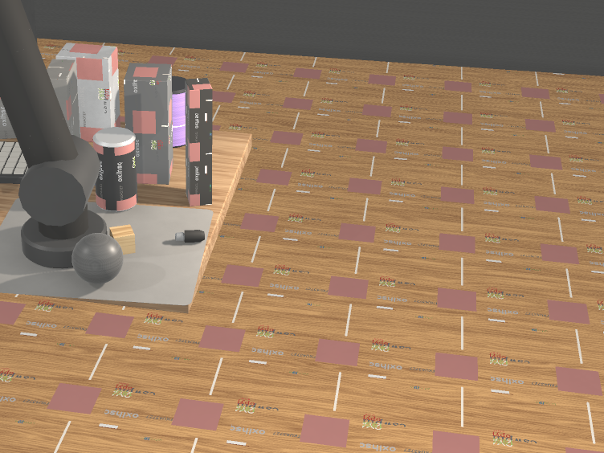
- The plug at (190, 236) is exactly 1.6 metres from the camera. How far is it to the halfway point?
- 0.8 metres
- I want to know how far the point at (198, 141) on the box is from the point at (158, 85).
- About 0.11 metres
